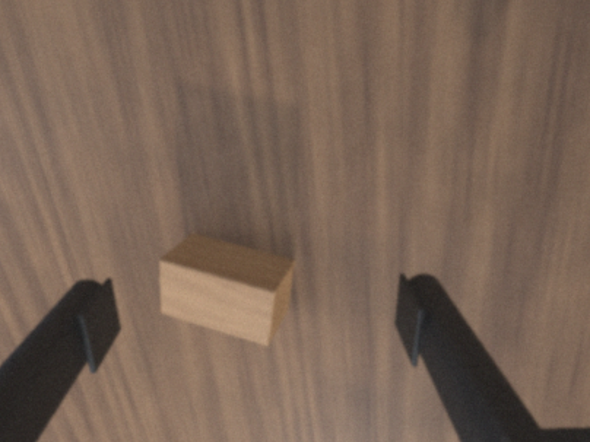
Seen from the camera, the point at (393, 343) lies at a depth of 218 mm.
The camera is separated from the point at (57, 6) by 202 mm.
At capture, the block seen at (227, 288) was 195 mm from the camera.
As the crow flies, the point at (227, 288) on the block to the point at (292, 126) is 78 mm.
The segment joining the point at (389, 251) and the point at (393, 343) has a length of 52 mm.
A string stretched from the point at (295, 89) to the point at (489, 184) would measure 89 mm.
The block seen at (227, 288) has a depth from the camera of 195 mm.
